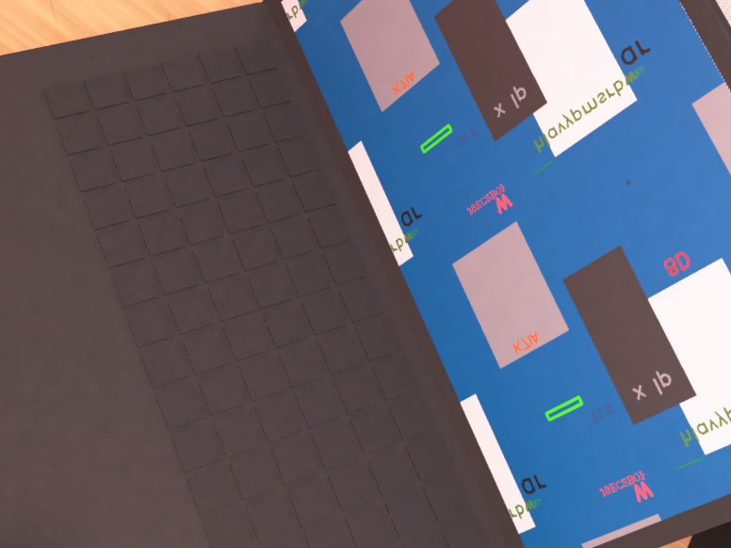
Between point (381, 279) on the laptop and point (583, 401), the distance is 11.4 cm.
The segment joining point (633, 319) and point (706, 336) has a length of 3 cm.
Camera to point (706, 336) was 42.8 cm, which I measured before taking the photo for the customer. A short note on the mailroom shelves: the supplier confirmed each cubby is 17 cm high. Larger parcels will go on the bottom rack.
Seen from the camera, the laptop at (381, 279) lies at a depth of 53 cm.
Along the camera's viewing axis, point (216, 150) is 53 cm out.
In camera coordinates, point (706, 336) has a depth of 42.8 cm.
